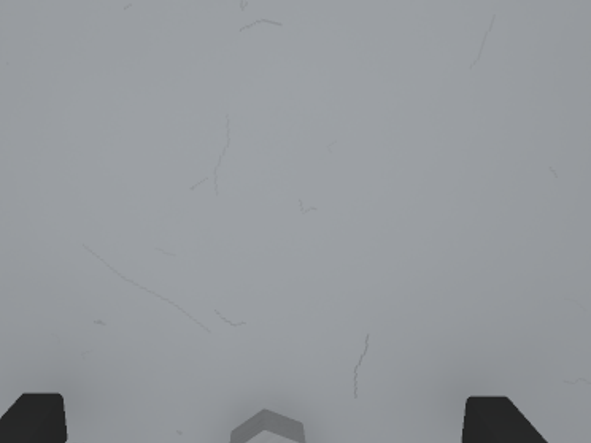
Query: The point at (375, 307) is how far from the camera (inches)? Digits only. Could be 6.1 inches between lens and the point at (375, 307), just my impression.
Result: 4.9
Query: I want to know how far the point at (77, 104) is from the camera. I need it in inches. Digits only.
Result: 4.4
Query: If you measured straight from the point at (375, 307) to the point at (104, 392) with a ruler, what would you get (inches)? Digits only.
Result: 2.9
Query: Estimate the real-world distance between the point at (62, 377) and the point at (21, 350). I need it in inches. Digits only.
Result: 0.5
